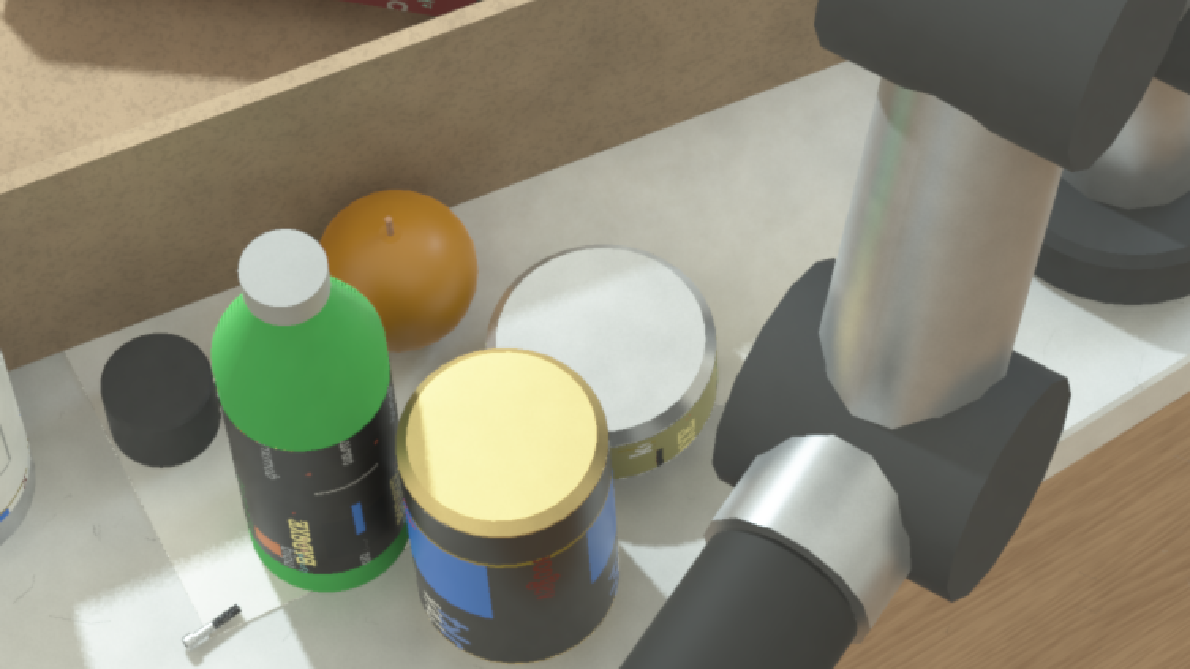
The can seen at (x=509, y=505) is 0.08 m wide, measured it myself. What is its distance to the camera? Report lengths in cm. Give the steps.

Actual span ≈ 8.0 cm, as given
Opposite edges: (408, 522), (612, 489)
Apparent span = √((612 - 408)² + (522 - 489)²) = 207 px
Focal length ≈ 5010 px
Depth = focal length · actual span / apparent span = 5010 · 8.0 / 207 = 193.6 cm
